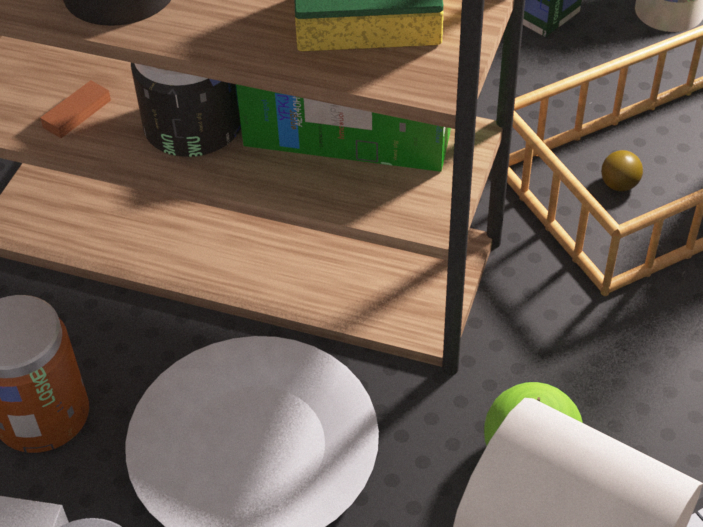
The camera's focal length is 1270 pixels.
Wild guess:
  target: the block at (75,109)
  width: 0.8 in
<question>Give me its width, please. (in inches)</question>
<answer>1 in</answer>
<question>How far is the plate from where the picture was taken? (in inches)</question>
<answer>41.8 in</answer>
